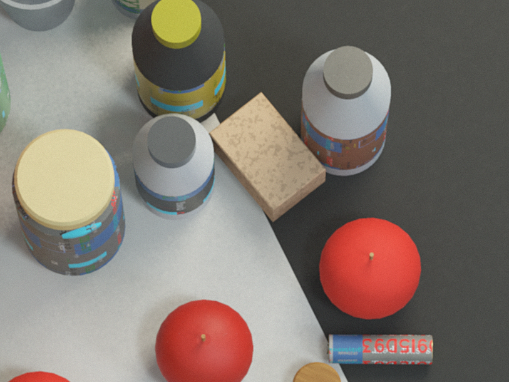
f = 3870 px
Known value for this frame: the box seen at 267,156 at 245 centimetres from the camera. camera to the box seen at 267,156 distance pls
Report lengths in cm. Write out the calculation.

Depth ≈ 245.0 cm (given)
So the depth is 245.0 cm.
